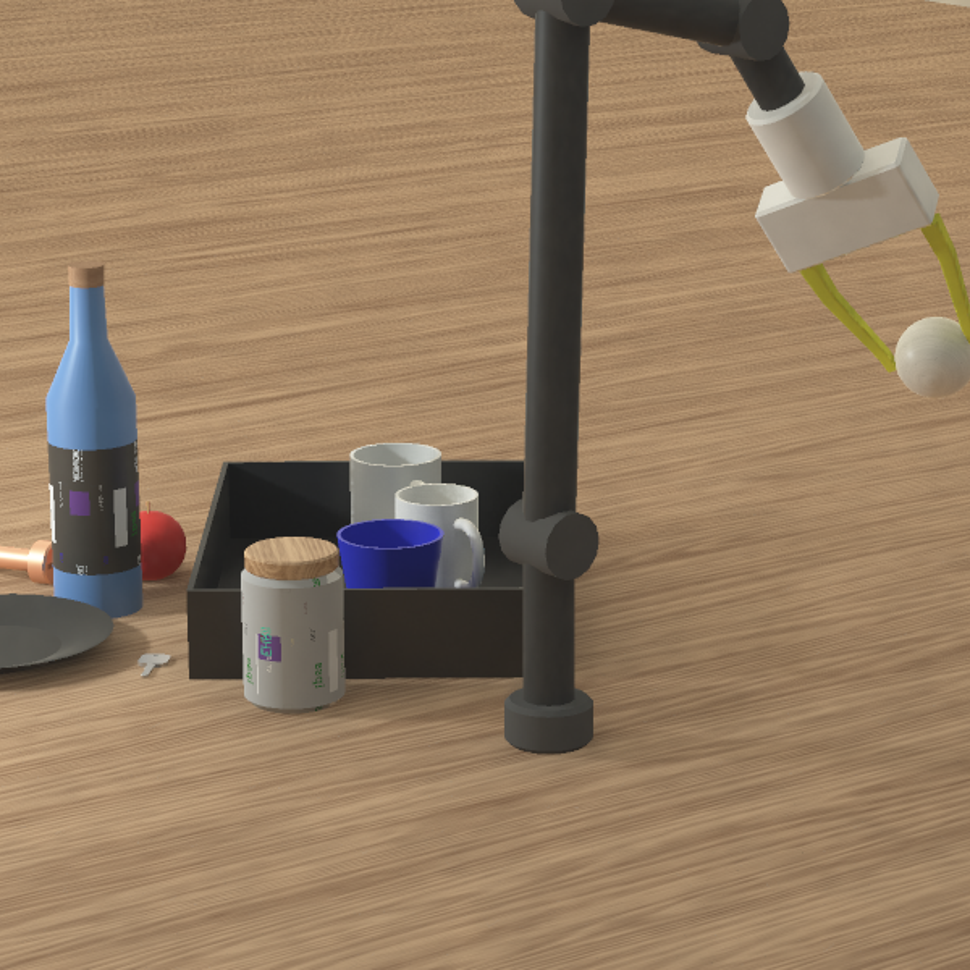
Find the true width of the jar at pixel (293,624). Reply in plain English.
The width across the jar at pixel (293,624) works out to 0.08 m.
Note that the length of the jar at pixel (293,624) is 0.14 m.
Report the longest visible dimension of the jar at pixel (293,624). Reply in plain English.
The true length of the jar at pixel (293,624), not its pixel size, is 0.14 m.
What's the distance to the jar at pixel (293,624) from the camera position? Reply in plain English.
The jar at pixel (293,624) sits 2.62 m from the camera.
